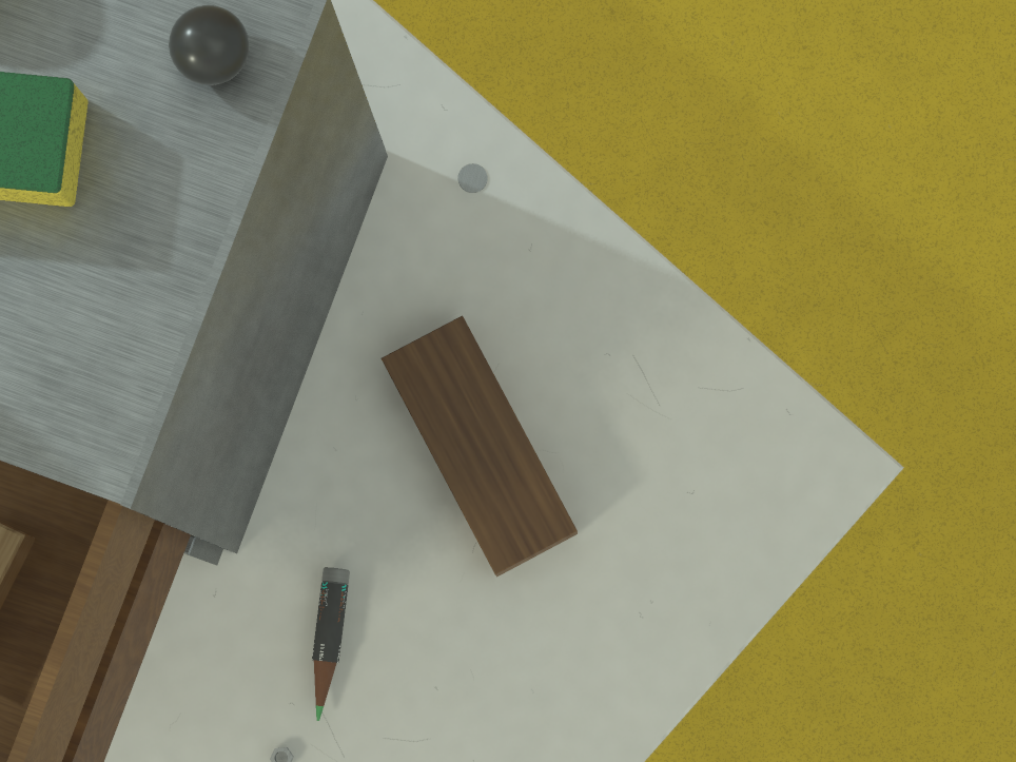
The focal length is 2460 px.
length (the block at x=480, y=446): 0.16 m
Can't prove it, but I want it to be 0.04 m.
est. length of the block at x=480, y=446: 0.16 m
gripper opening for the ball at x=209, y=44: 0.04 m
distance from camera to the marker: 1.57 m
